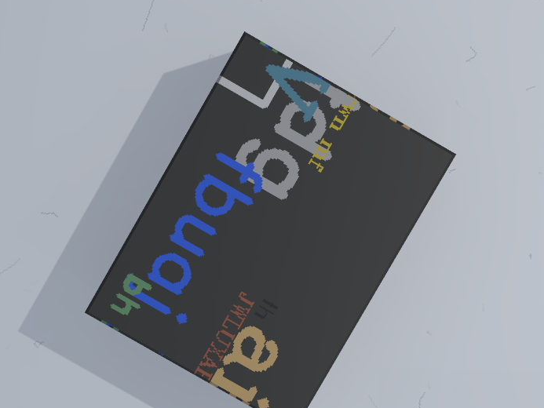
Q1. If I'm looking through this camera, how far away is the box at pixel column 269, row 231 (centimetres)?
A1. 21.7 cm

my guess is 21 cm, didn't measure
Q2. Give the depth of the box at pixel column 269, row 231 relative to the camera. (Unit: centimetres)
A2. 21.7 cm

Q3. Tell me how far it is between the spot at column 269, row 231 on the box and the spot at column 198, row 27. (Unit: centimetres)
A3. 6.6 cm

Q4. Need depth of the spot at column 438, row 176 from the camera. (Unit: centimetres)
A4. 21.7 cm

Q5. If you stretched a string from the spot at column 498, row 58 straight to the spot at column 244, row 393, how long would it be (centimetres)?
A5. 11.8 cm

